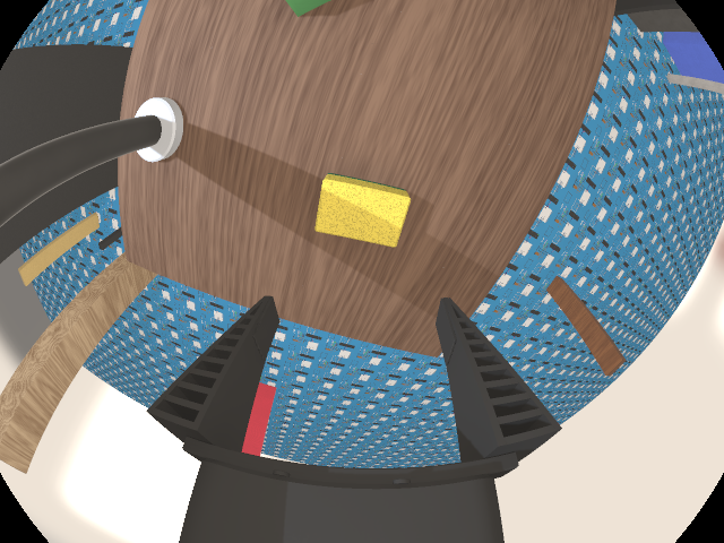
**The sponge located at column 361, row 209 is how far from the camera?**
27.1cm

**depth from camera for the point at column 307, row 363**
174.5cm

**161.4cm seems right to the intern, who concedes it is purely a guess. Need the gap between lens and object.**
174.5cm

